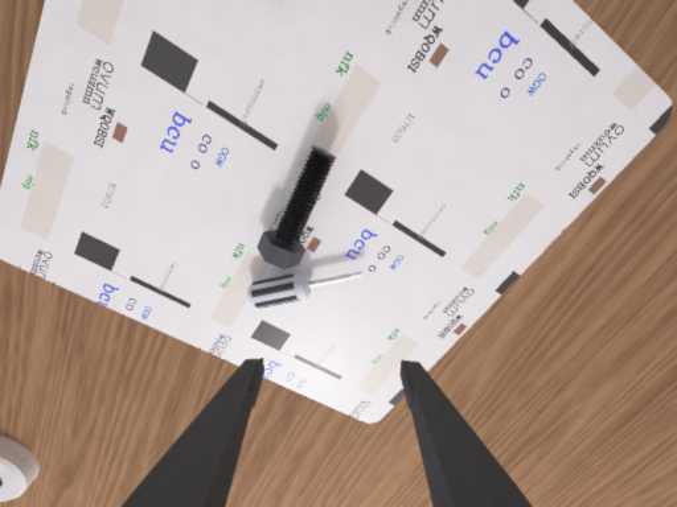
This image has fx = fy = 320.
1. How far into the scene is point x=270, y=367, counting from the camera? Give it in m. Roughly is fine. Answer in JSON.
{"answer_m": 0.32}
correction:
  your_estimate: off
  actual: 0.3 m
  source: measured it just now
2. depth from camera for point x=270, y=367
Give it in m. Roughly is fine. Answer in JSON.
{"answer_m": 0.3}
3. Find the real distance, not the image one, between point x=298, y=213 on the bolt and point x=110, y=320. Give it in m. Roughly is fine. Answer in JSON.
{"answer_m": 0.2}
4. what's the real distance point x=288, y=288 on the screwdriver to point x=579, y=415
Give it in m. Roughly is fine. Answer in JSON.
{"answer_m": 0.33}
